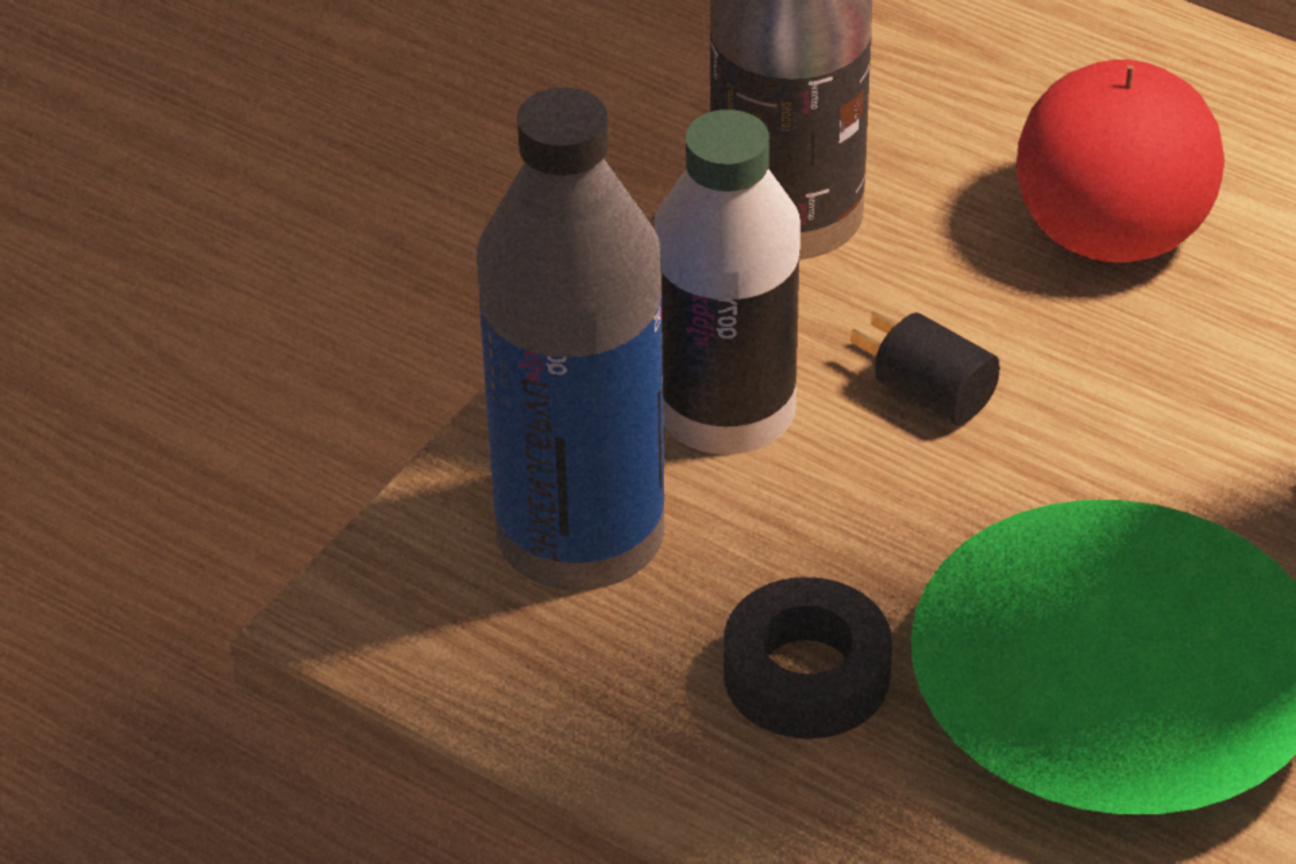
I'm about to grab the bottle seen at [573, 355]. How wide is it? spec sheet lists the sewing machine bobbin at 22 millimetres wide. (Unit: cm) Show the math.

Depth ≈ 114.7 cm
Endpoints: (482, 341), (660, 336)
Apparent span = √((660 − 482)² + (341 − 336)²) = 178 px
Focal length ≈ 3300 px
Actual span = depth × apparent span ÷ focal length = 114.7 × 178 ÷ 3300 = 6.2 cm
